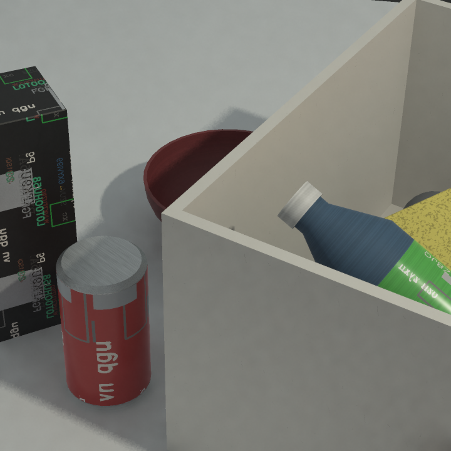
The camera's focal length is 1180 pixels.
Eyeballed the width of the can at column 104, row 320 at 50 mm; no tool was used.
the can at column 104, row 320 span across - 65 mm
